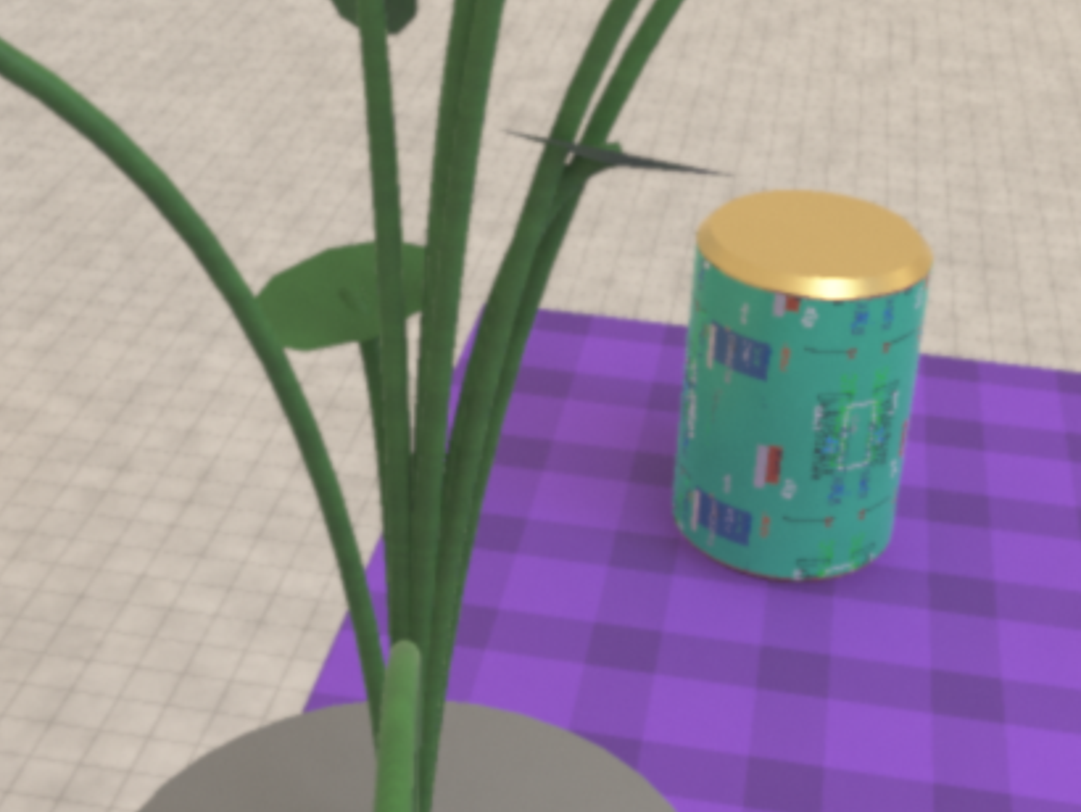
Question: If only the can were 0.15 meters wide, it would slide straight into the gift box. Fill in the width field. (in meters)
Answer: approximately 0.071 meters

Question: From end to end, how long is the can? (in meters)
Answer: approximately 0.125 meters

